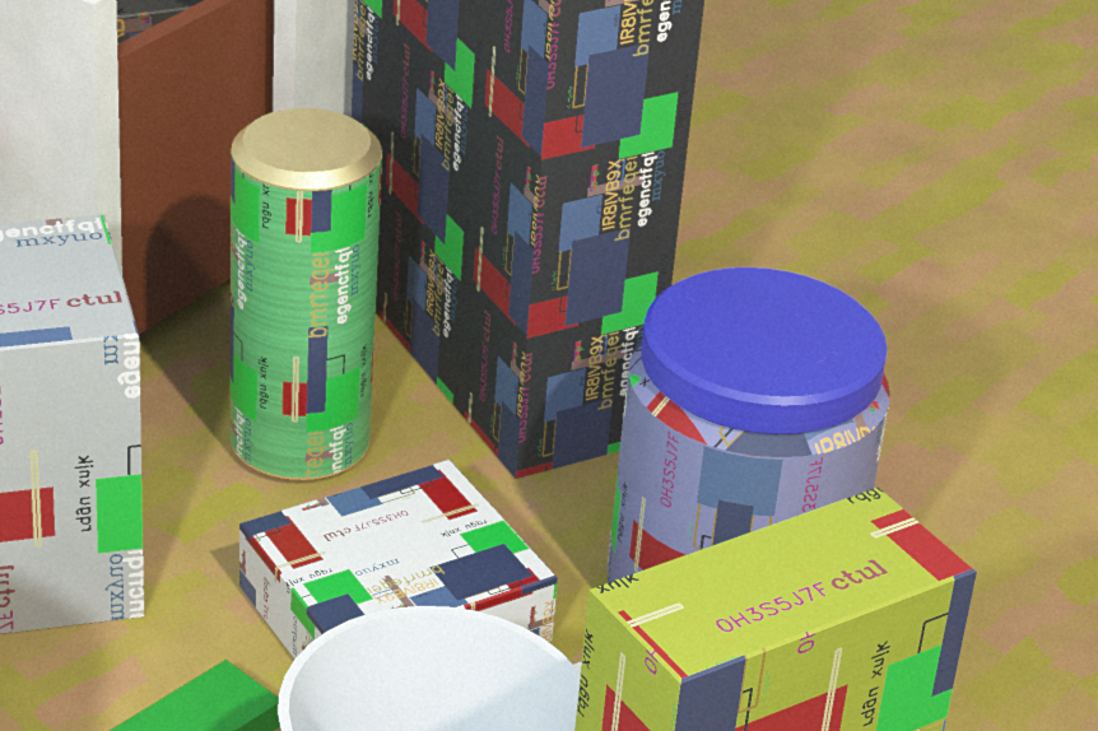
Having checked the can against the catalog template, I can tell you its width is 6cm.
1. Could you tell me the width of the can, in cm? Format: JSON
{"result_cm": 6}
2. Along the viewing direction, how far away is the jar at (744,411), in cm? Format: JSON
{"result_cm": 98.1}
